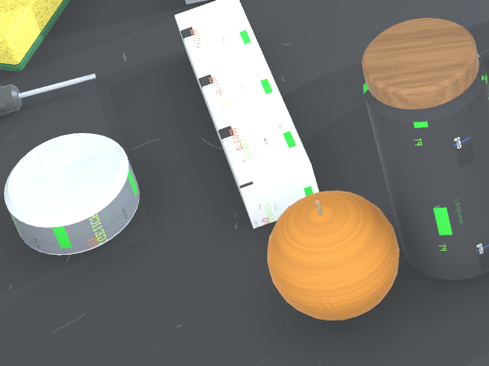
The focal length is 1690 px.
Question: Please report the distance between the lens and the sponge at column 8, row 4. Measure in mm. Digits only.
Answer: 1259

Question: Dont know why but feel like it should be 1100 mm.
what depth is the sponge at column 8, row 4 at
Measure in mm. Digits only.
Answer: 1259

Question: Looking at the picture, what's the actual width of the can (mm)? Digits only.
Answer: 83

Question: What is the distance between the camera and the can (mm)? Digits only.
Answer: 1081

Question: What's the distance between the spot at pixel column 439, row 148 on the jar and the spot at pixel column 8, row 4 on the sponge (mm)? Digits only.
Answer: 442

